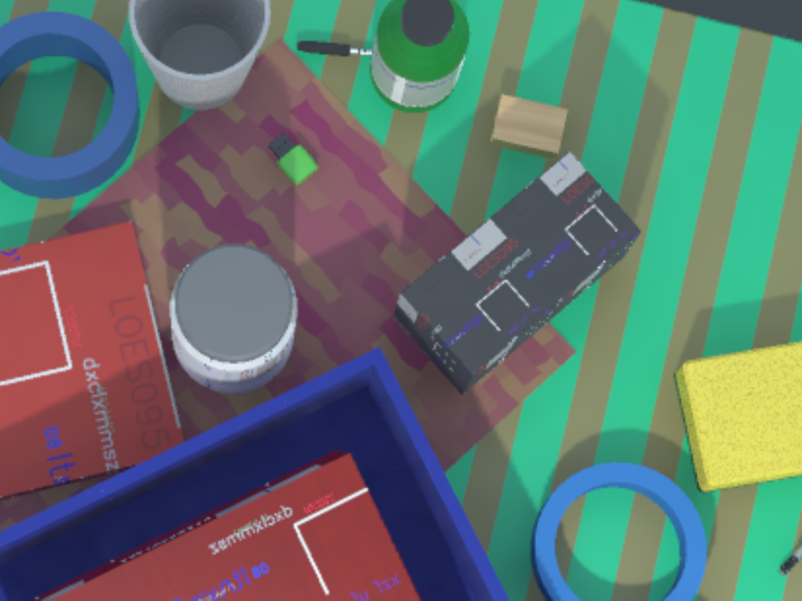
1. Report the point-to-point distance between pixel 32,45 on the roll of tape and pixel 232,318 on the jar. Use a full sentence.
The Euclidean distance from pixel 32,45 on the roll of tape to pixel 232,318 on the jar measures 0.23 m.
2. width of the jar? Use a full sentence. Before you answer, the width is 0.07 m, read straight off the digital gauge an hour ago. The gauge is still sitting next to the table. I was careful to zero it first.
In reality, the jar is 0.07 m wide.
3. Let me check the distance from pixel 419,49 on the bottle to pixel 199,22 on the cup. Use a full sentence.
A straight line from pixel 419,49 on the bottle to pixel 199,22 on the cup would be 0.17 m long.
